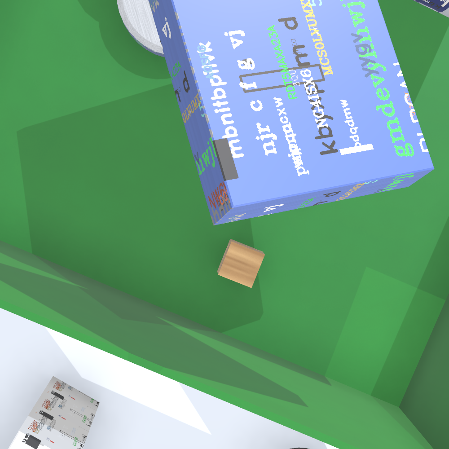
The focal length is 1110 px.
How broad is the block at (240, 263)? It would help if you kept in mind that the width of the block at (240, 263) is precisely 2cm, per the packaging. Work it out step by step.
Physical size = 2.0 cm (from the question)
Answer: 2.0 cm
